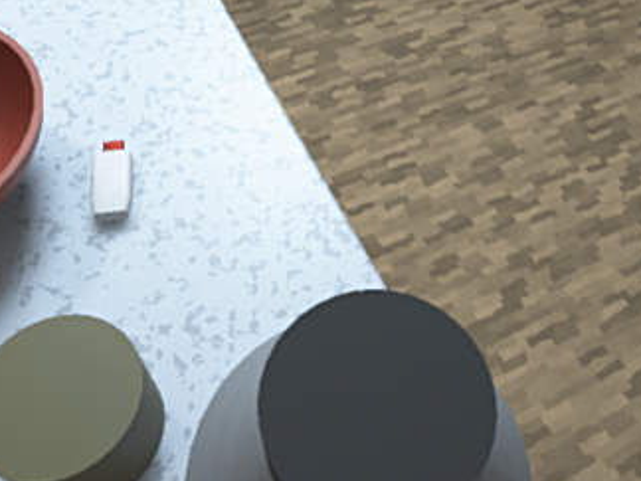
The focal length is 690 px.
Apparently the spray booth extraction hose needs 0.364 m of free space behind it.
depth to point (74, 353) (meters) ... 0.2
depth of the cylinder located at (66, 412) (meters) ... 0.191
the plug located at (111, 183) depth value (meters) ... 0.261
